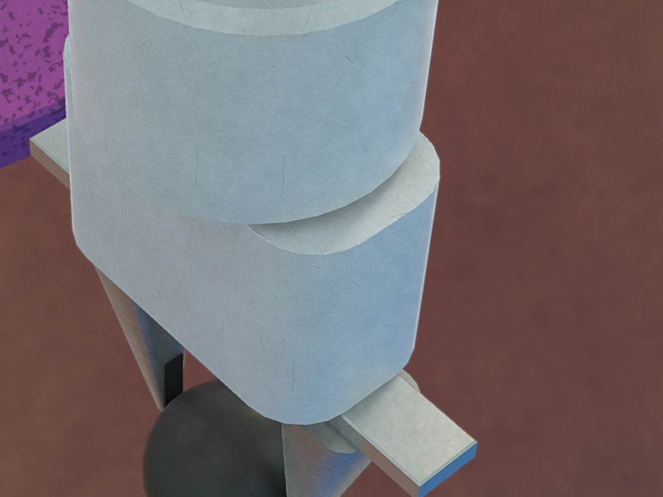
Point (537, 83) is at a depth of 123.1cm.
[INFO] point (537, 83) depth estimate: 123.1cm
